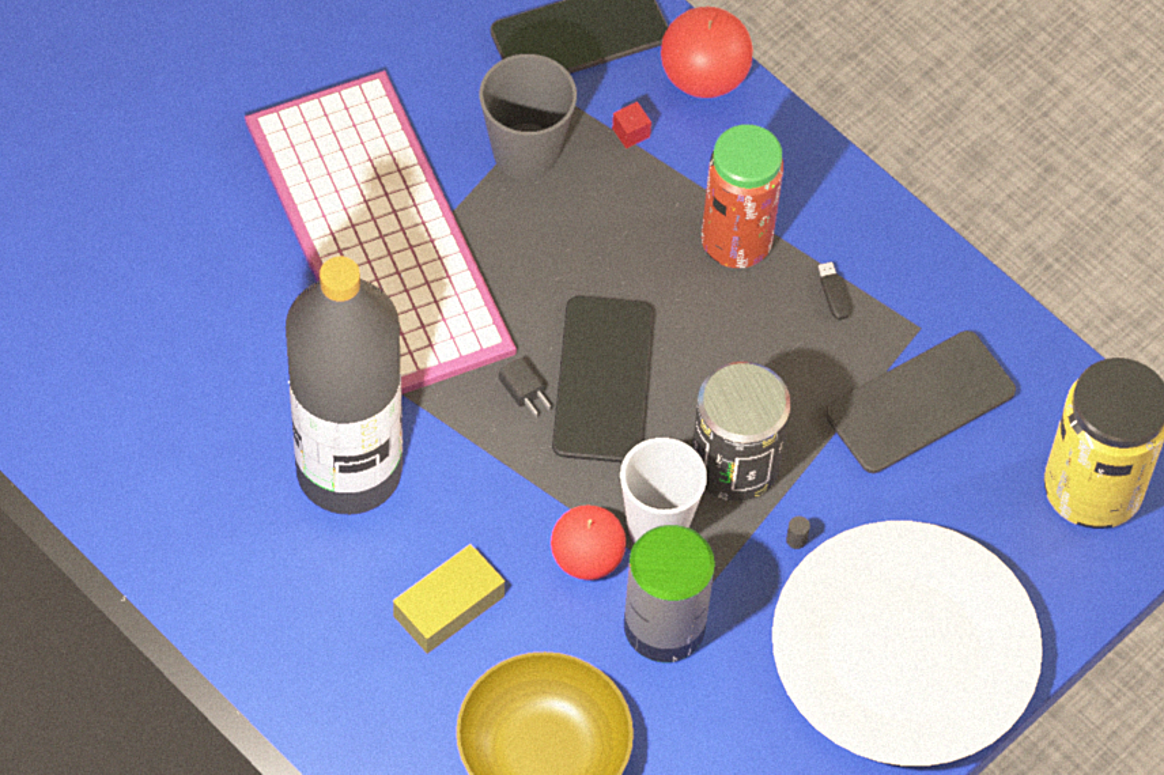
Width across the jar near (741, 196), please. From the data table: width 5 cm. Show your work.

Actual size = 5.0 cm (given)
Answer: 5.0 cm
